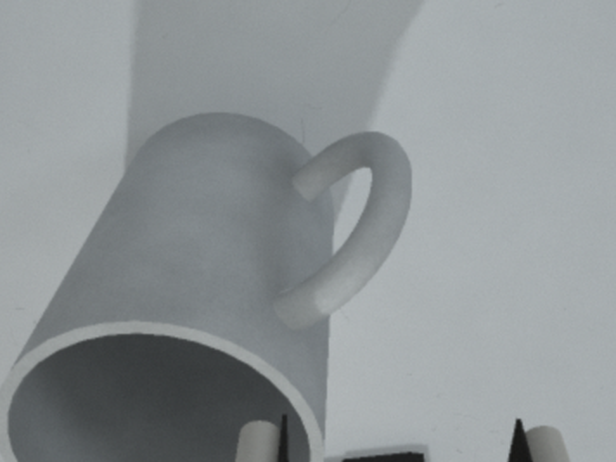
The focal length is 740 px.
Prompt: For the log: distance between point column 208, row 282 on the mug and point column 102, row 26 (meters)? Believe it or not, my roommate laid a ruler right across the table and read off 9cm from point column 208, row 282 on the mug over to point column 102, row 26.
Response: 0.09 m

